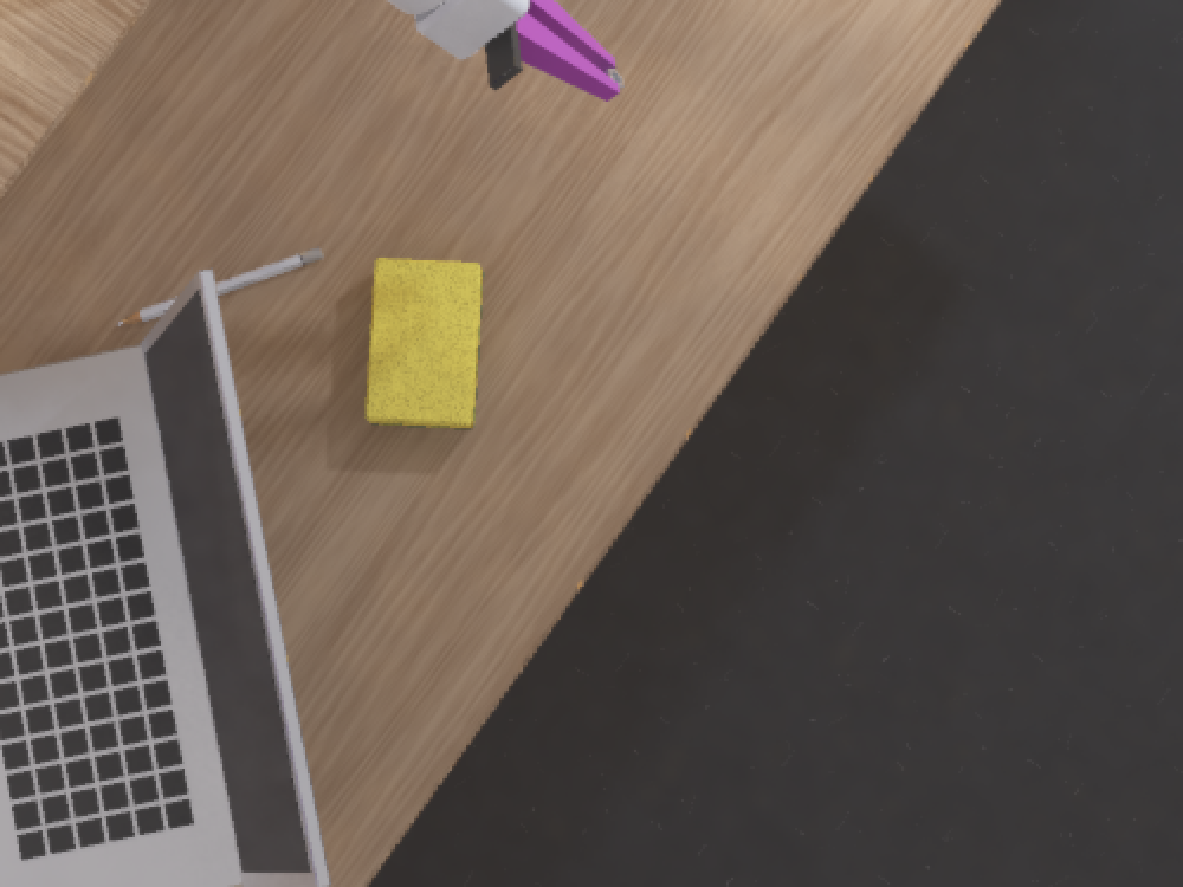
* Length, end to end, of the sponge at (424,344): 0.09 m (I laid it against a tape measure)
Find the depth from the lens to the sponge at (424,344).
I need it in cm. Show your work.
Actual span = 9.0 cm (your figure)
Edge pixels: (419, 427), (429, 261)
Apparent span = √((429 − 419)² + (427 − 261)²) = 166 px
Focal length ≈ 2550 px
Depth = focal length × actual span / apparent span = 2550 × 9.0 / 166 = 138.3 cm
